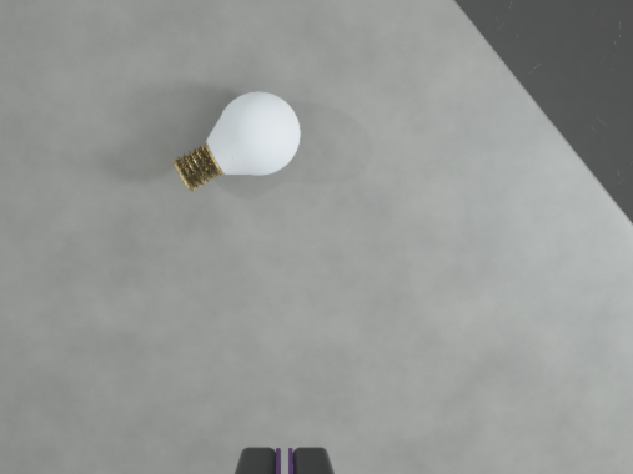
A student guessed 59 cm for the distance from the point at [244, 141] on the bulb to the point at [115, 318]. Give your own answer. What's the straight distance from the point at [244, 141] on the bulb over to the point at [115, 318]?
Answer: 17.1 cm
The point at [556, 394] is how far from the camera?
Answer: 48.5 cm
